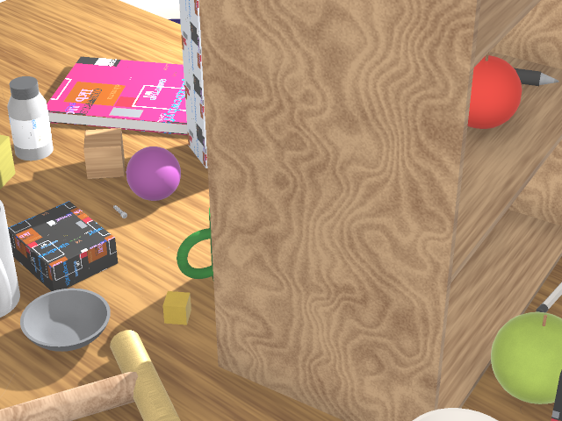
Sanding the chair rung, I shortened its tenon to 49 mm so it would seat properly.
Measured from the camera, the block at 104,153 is 1172 mm away.
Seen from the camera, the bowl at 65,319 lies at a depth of 994 mm.
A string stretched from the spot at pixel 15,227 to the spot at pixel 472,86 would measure 461 mm.
